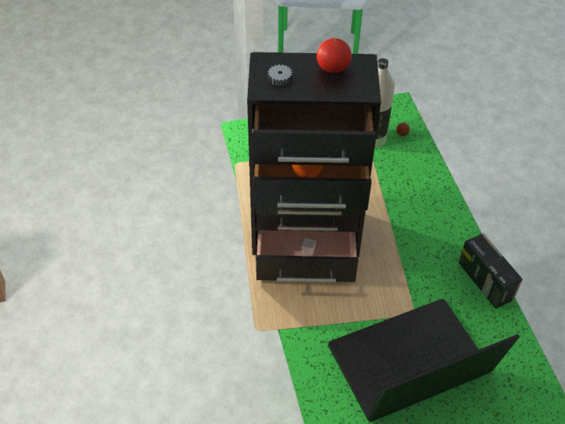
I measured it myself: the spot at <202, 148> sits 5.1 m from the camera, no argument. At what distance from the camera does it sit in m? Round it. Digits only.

5.1

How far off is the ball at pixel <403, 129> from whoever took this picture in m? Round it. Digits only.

3.4

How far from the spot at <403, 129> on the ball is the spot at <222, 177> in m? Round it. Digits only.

1.8

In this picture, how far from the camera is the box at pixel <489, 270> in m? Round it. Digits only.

2.8

